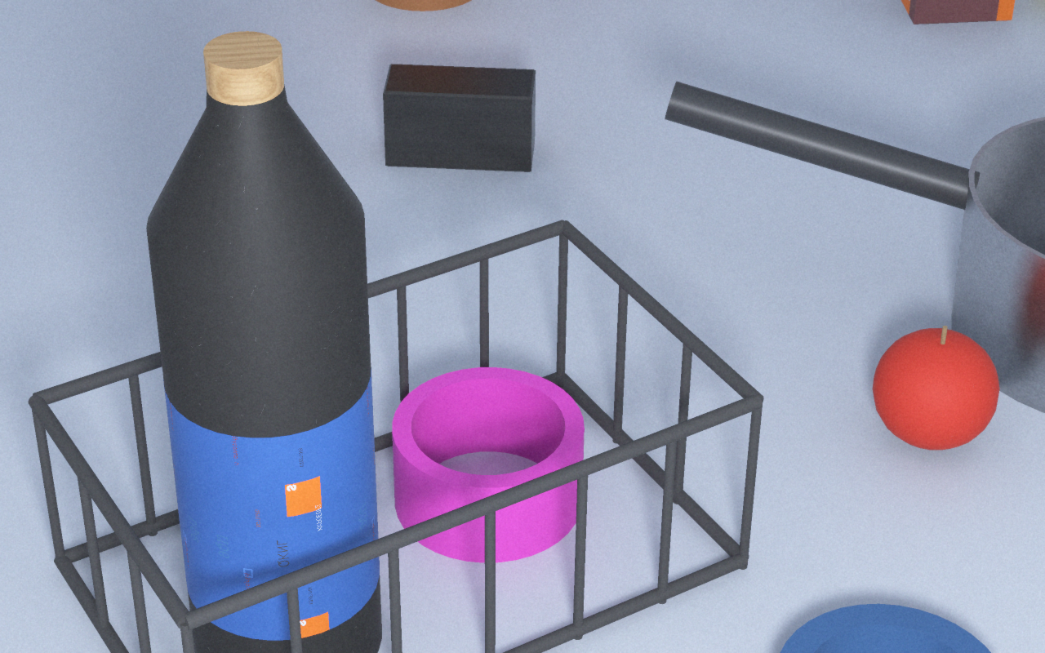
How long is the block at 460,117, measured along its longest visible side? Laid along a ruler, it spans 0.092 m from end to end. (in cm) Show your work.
True size = 9.2 cm (your figure)
So the length is 9.2 cm.
